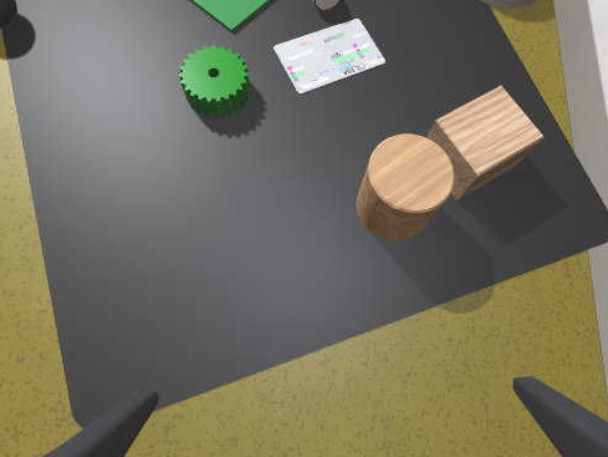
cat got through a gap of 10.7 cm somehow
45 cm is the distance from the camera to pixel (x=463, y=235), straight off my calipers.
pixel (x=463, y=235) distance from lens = 45 cm
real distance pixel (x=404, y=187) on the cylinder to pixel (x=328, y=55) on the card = 23.1 cm
